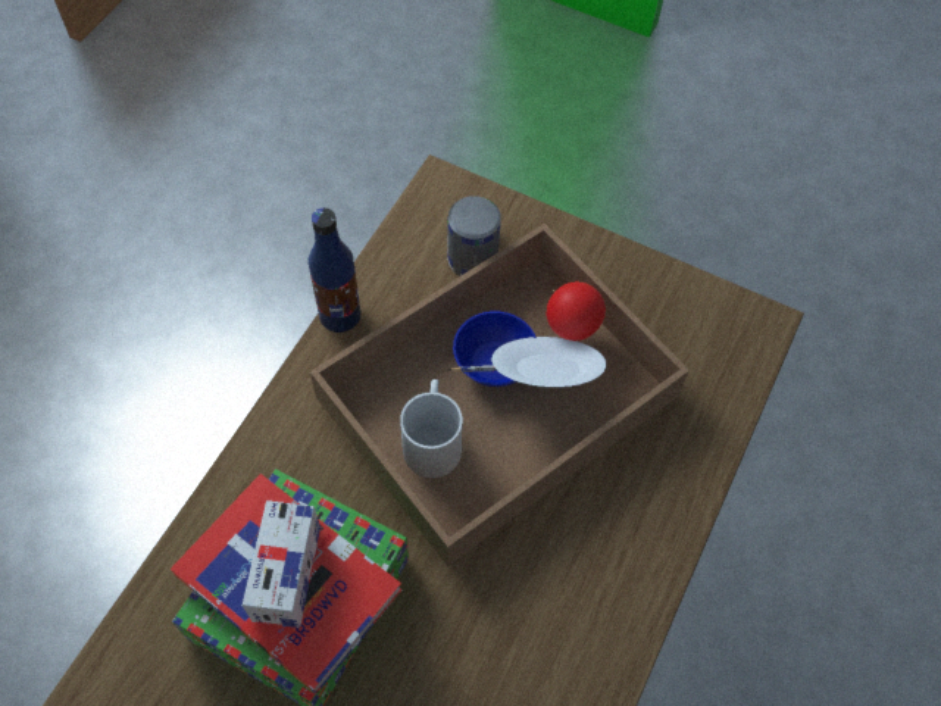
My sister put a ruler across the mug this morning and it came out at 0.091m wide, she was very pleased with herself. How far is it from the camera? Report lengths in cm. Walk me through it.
Real size = 9.1 cm (from the question)
Edge pixels: (402, 428), (460, 428)
Size in the image = 460 − 402 = 58 px
Focal length ≈ 1040 px
Distance from the camera = focal length × real size / size in the image = 1040 × 9.1 / 58 = 163.2 cm
